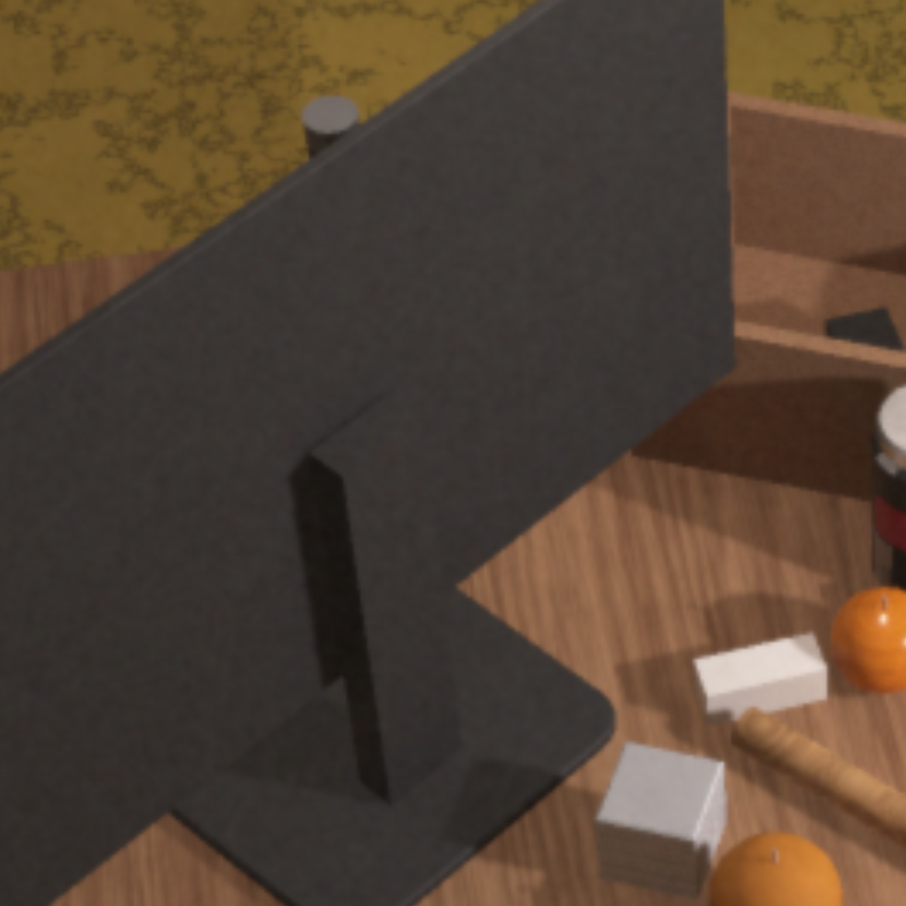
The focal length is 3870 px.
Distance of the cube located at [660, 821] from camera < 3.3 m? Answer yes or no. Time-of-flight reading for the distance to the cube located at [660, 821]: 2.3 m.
yes
